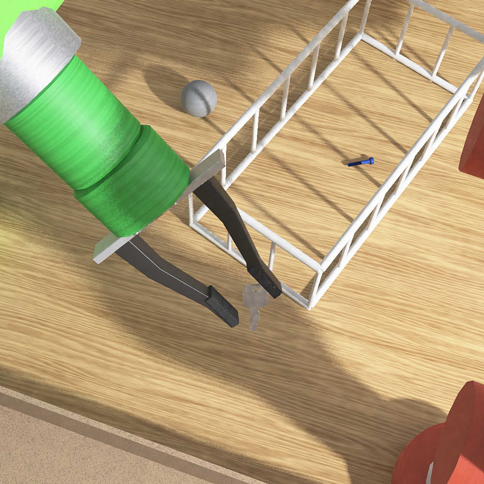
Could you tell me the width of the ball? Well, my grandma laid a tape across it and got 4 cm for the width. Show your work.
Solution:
Actual size = 4.0 cm (your figure)
There's nothing to calculate: the width is 4.0 cm.
